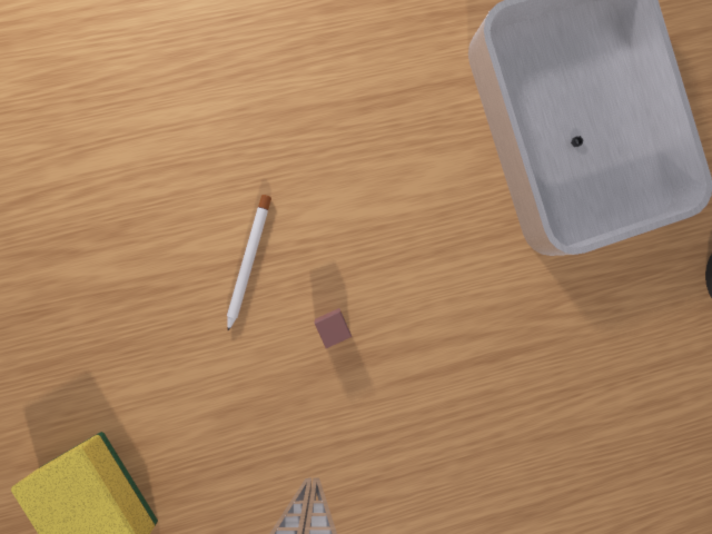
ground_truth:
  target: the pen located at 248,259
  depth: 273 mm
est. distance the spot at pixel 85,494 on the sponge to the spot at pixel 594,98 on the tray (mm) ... 465
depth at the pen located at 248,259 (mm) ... 273
